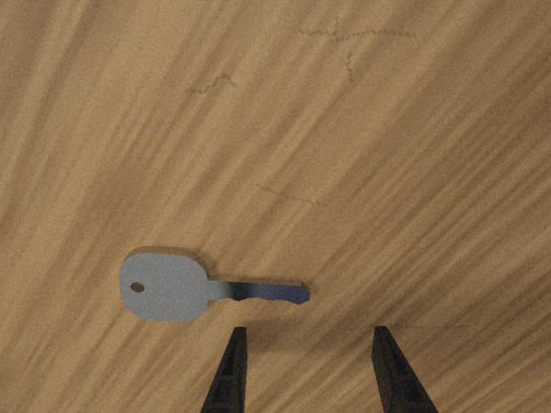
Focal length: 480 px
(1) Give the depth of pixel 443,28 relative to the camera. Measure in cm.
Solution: 10.7
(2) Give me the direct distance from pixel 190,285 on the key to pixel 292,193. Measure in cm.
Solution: 4.2
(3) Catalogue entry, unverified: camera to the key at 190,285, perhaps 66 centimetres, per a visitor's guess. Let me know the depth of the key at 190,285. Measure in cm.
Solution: 14
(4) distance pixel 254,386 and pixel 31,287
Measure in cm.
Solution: 8.2
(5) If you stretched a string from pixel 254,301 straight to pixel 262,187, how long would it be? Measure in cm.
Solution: 4.1
